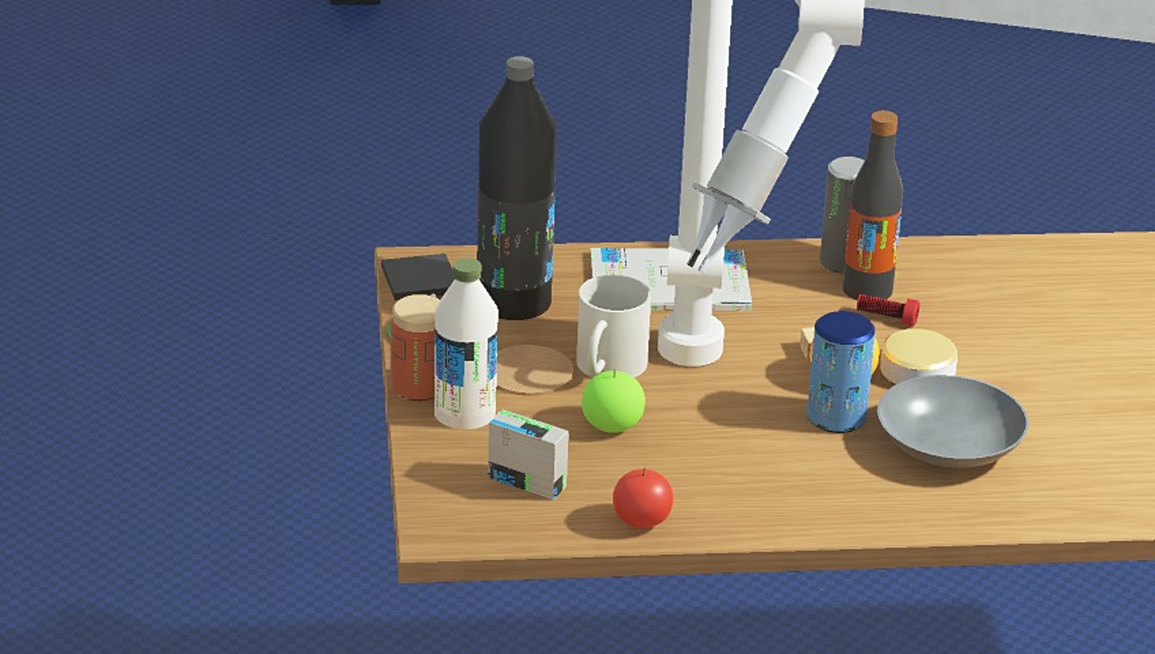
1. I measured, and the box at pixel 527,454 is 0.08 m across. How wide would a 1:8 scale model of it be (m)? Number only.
0.01
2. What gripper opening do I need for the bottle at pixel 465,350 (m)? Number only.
0.06
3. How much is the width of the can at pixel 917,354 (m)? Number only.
0.08
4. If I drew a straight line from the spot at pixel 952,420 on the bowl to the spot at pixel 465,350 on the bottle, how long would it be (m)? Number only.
0.51
